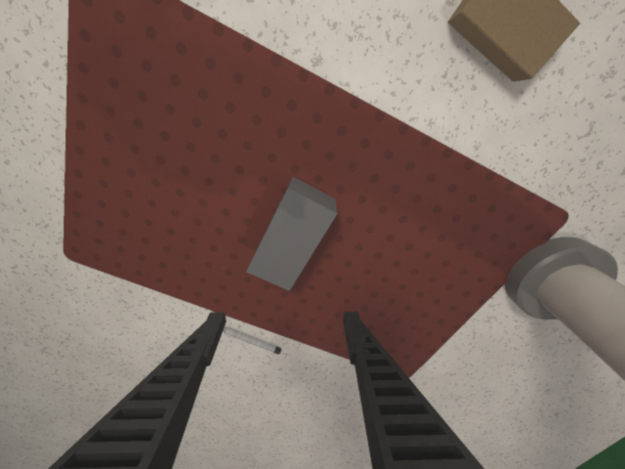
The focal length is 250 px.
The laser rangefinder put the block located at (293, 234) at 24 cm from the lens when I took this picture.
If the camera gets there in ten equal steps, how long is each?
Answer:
That comes to 2.4 cm.
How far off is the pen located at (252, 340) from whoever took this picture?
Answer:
35.8 cm.
